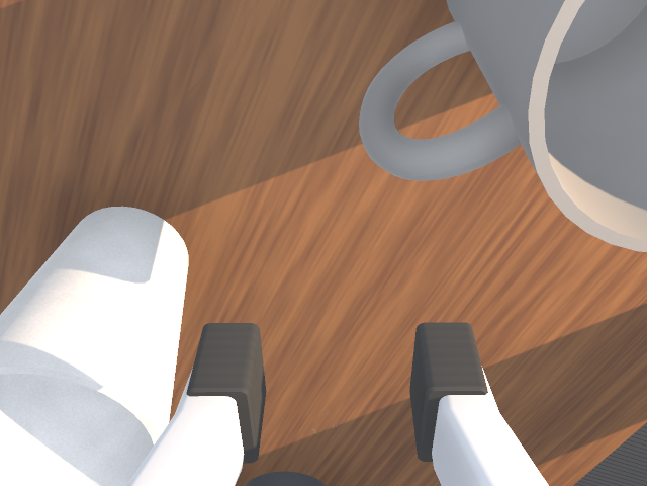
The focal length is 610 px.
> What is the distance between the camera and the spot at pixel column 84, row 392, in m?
0.245 metres.
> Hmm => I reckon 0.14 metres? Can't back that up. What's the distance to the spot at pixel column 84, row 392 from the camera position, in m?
0.245 metres.
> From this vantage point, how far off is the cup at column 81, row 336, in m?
0.189 metres.
